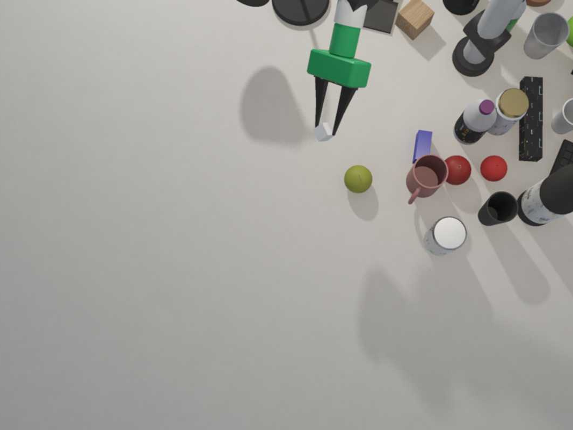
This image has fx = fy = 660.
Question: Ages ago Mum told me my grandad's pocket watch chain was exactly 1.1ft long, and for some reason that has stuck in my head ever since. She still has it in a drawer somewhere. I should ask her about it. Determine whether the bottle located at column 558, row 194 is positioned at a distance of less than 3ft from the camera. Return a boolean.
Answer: False

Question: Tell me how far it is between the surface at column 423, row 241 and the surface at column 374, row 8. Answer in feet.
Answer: 2ft.

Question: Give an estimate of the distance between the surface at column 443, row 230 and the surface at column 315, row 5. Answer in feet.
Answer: 2ft.

